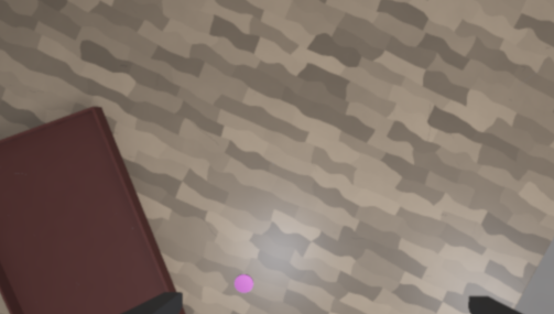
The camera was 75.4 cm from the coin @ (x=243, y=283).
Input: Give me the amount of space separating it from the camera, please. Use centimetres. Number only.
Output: 75.4
